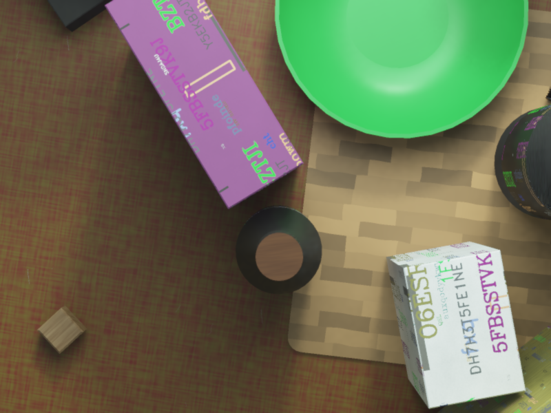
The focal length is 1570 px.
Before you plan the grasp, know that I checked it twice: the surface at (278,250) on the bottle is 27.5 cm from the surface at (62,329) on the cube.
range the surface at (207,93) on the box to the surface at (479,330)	24.4 cm
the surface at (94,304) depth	122.7 cm
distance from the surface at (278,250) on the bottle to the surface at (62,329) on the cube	27.5 cm
